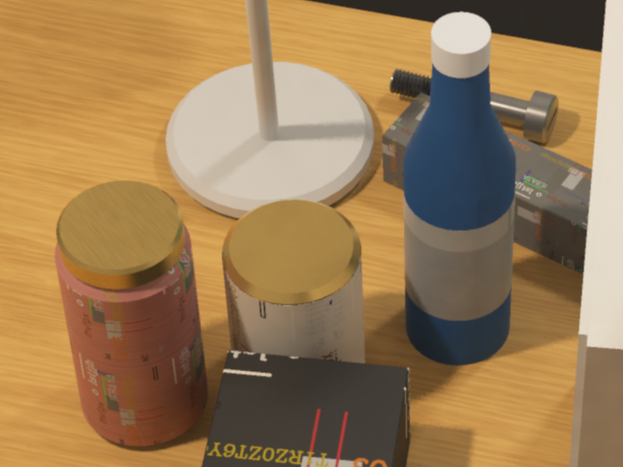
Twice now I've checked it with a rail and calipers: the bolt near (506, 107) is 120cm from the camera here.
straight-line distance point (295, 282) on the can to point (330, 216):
4cm
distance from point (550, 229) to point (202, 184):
17.2cm
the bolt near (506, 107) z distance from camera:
120cm
